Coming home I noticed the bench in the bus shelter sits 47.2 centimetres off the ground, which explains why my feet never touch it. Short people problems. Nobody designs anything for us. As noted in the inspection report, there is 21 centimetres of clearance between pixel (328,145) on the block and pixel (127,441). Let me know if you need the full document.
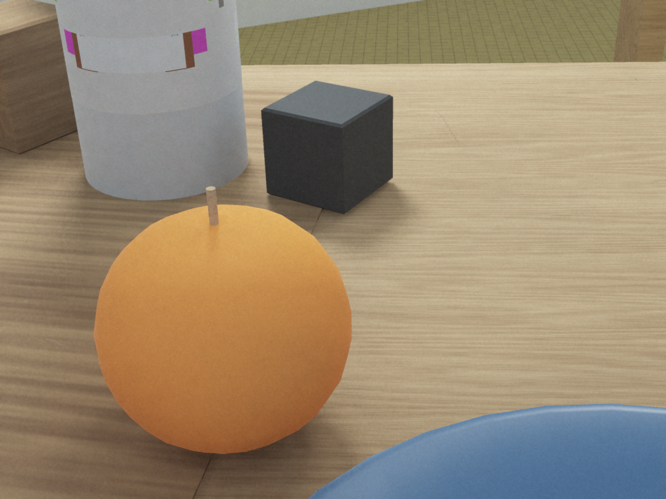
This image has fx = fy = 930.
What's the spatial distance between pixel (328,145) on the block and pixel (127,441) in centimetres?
Measured point to point, pixel (328,145) on the block and pixel (127,441) are 21 centimetres apart.
